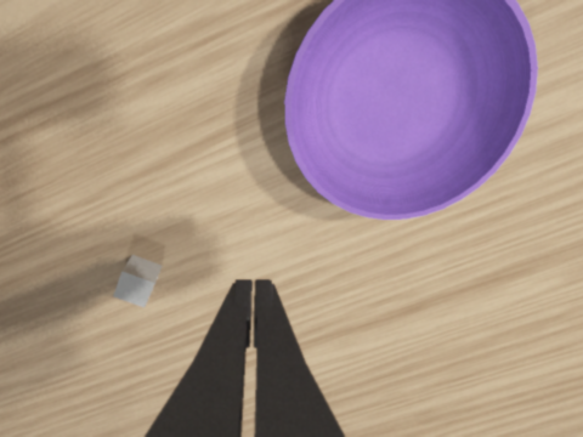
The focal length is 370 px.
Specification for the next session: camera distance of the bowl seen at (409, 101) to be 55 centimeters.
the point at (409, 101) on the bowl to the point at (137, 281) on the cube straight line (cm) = 19.1
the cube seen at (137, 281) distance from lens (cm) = 22.6
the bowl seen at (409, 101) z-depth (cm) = 21.1
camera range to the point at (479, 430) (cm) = 33.2
